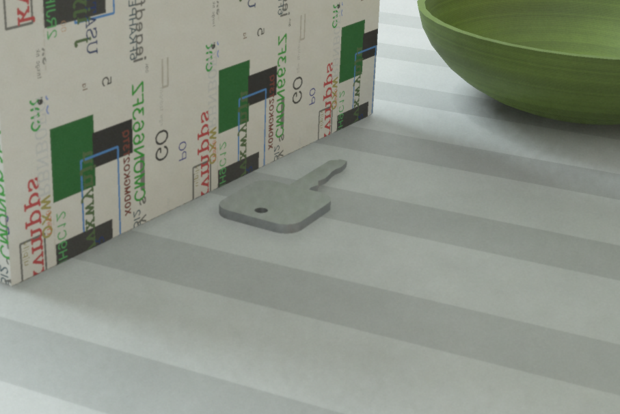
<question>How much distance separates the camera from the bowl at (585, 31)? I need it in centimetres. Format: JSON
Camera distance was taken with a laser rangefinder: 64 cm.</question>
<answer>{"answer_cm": 64}</answer>
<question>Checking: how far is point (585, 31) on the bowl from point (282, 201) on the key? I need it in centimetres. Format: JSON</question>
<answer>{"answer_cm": 27.8}</answer>
